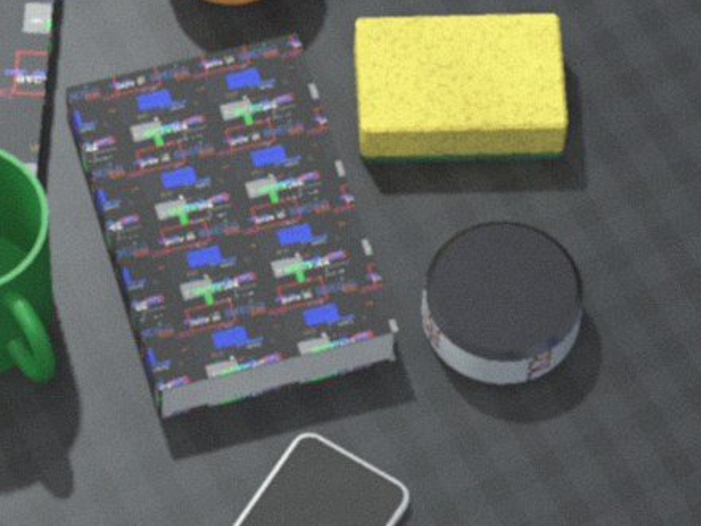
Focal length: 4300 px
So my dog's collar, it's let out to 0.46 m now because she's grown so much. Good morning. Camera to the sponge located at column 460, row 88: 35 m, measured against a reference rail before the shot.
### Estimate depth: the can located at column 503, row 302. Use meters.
2.29 m

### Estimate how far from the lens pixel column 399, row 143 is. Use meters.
2.35 m

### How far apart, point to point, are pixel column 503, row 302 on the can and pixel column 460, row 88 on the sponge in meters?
0.13 m

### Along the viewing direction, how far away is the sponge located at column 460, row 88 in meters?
About 2.35 m, going by the photo. Is 35 m a typo?

